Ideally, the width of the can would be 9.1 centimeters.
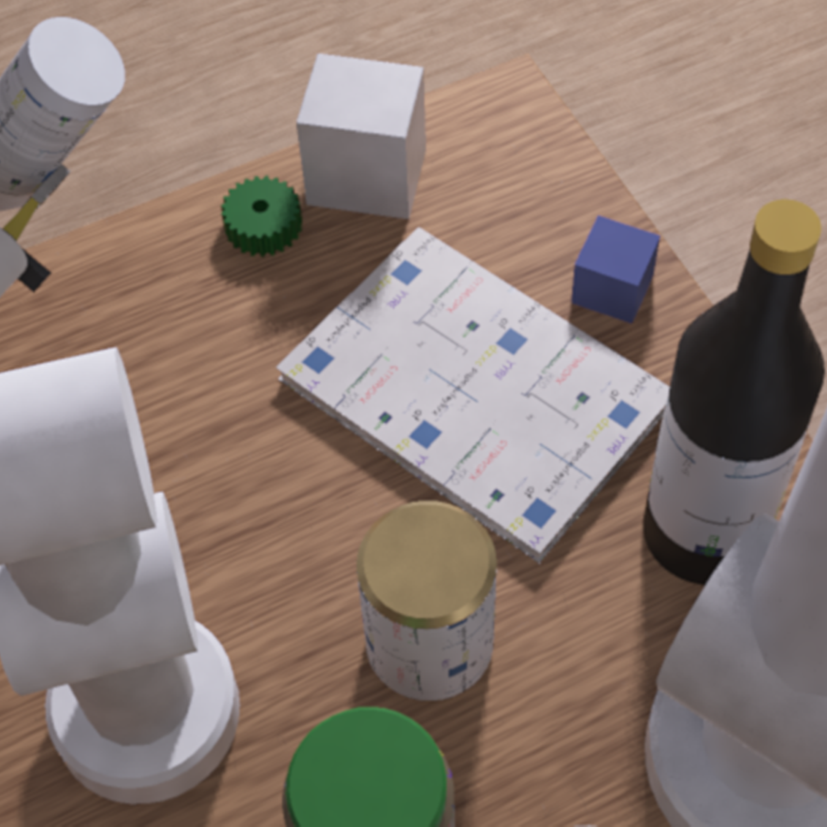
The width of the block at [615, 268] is 4.8 centimeters.
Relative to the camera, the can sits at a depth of 83.4 centimeters.
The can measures 7 centimeters across.
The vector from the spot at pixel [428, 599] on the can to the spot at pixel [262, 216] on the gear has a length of 35.1 centimeters.
